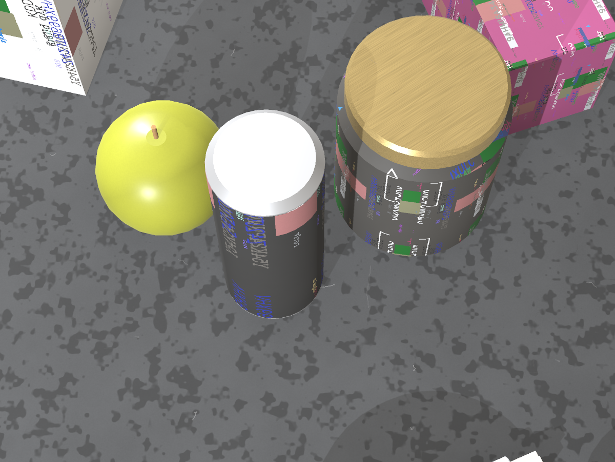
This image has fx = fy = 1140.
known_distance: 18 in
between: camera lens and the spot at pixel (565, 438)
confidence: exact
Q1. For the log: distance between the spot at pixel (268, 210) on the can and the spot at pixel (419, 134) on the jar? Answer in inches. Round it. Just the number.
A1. 3

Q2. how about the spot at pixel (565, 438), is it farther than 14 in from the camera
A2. Yes.

